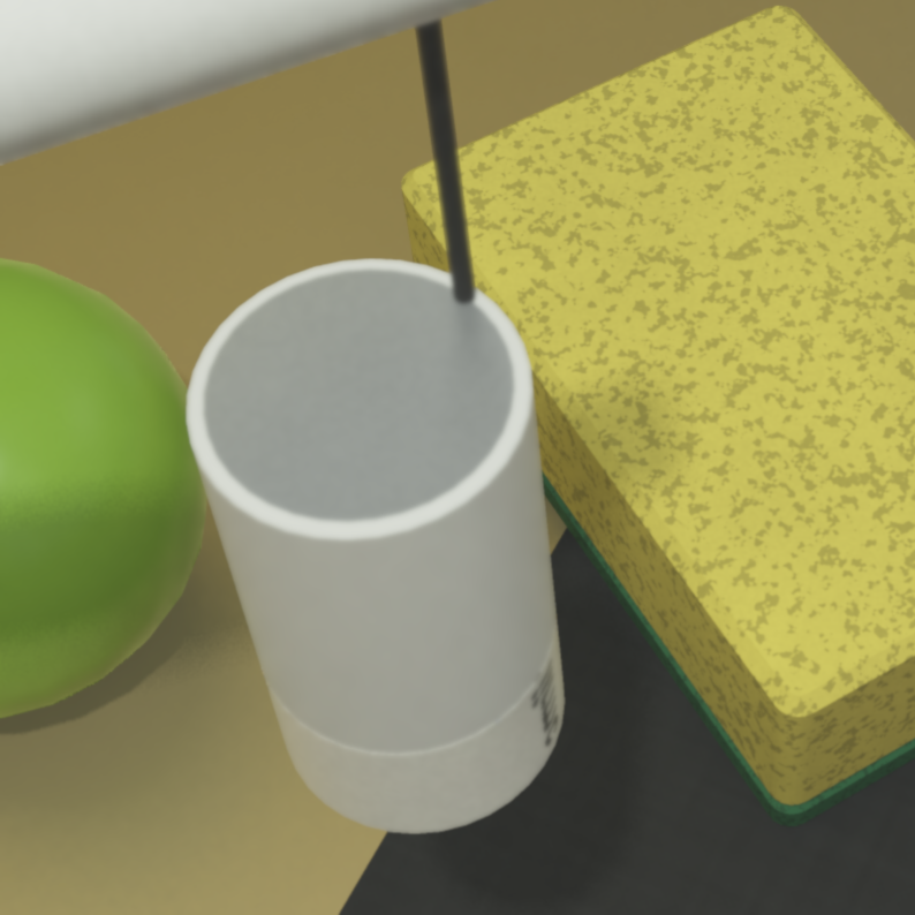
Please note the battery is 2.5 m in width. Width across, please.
Roughly 2.5 centimetres. The 2.5 m figure must have the wrong number or unit.

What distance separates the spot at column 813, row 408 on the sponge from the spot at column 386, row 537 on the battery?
Around 16.8 centimetres.

